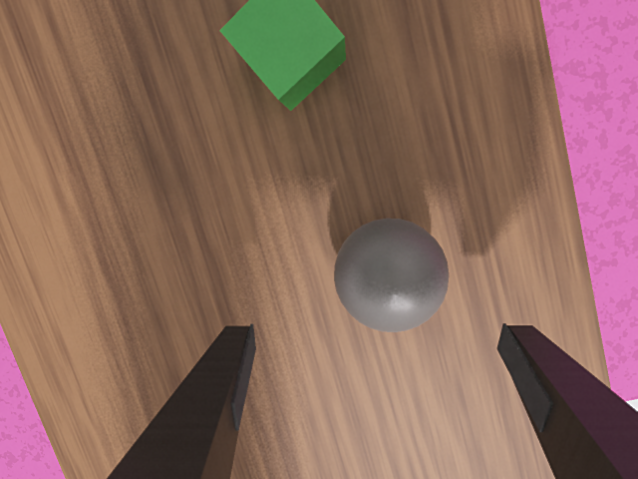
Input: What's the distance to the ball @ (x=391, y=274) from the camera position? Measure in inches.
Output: About 4.9 in
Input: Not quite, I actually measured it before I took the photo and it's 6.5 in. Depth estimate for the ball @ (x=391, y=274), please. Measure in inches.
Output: 6.5 in
